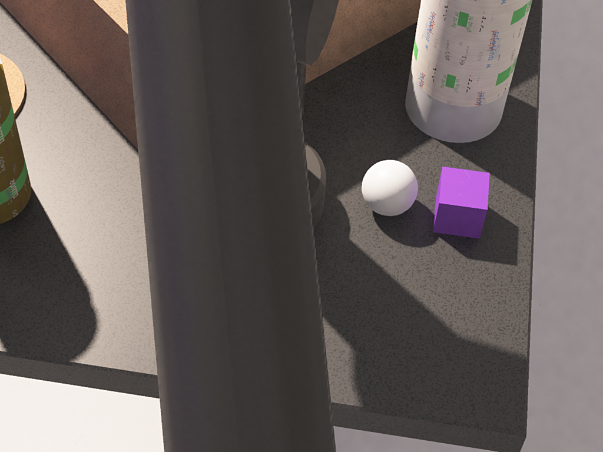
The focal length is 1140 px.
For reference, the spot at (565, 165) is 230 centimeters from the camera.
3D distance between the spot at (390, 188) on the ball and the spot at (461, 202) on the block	6.4 centimeters
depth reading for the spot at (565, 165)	230 centimeters
